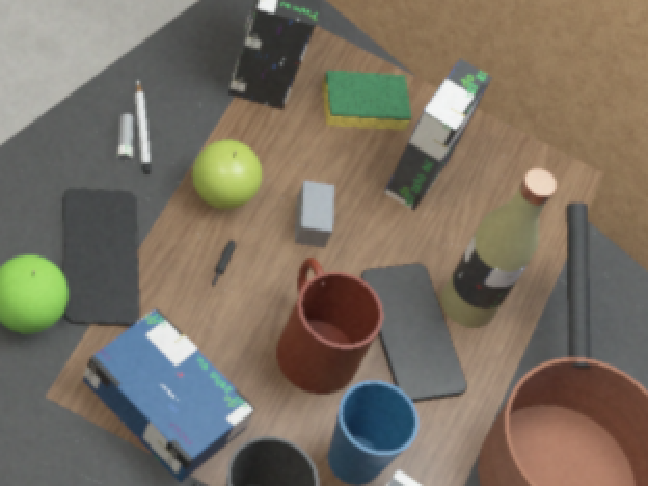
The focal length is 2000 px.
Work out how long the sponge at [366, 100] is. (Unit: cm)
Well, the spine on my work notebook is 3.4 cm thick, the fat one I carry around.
9 cm
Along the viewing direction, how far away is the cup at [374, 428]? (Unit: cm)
194 cm
